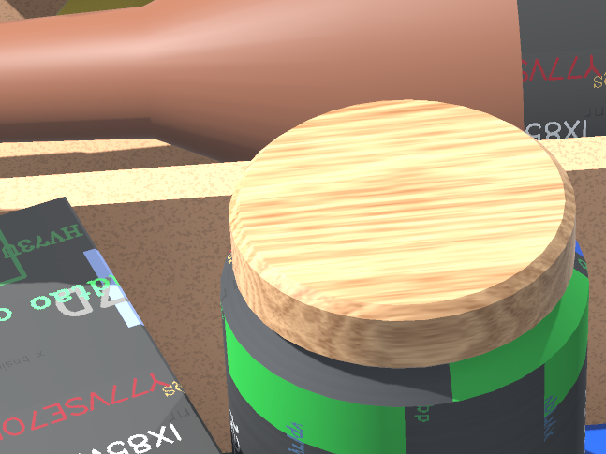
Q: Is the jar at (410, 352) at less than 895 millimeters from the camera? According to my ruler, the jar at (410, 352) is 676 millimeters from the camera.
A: yes
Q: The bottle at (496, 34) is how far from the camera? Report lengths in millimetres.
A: 884 millimeters
